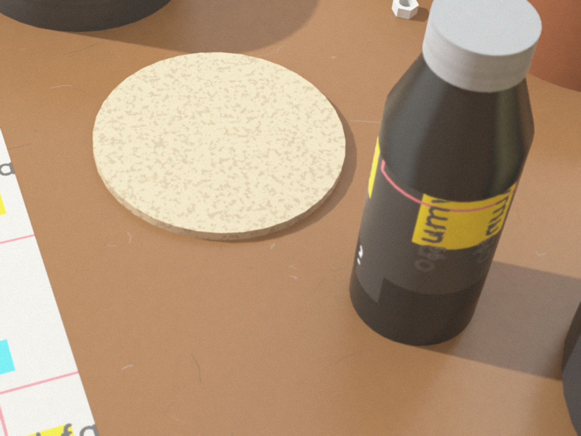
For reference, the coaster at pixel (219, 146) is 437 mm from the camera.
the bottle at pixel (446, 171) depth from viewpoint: 326 mm
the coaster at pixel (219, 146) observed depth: 437 mm
